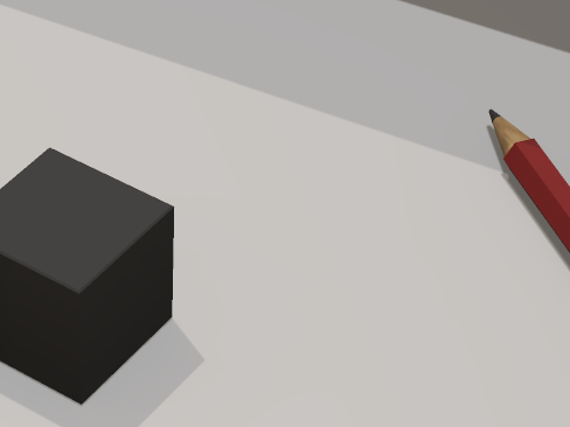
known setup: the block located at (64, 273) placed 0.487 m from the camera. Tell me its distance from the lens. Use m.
0.487 m
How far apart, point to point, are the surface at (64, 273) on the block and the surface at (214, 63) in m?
0.133 m
